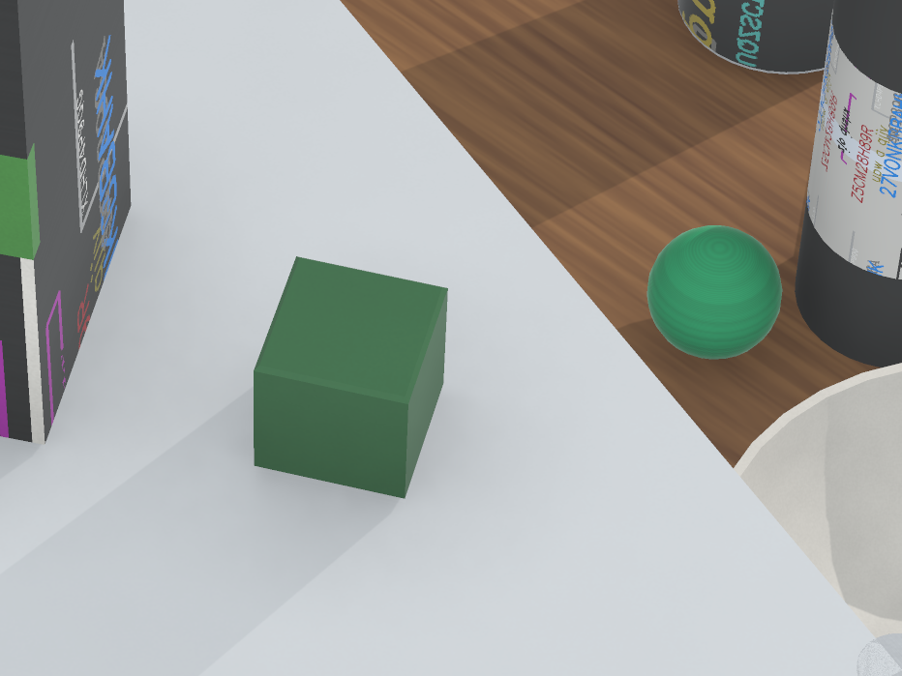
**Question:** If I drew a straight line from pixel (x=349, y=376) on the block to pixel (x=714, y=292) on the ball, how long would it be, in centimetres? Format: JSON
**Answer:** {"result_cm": 39.9}

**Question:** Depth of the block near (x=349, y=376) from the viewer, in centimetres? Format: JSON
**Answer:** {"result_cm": 88.9}

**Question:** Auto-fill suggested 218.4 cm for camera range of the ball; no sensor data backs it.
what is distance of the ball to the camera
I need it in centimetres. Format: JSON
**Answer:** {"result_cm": 127.1}

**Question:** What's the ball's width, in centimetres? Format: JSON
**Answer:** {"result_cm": 3.9}

